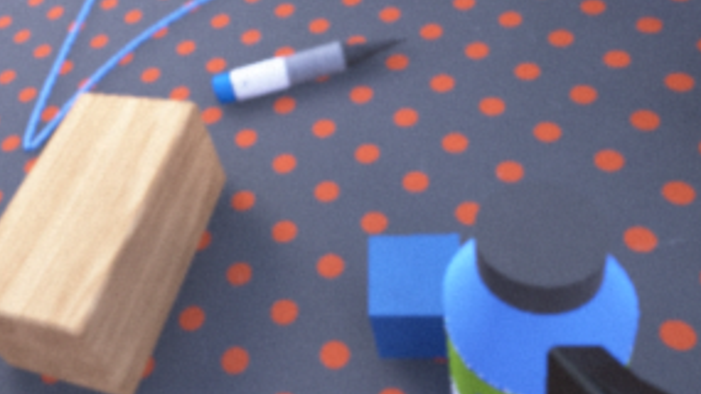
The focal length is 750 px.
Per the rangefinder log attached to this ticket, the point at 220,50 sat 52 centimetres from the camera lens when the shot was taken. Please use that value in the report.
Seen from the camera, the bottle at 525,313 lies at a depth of 25.3 centimetres.
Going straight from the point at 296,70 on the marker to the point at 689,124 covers 21.5 centimetres.
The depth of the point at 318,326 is 38.2 centimetres.
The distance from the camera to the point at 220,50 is 52 centimetres.
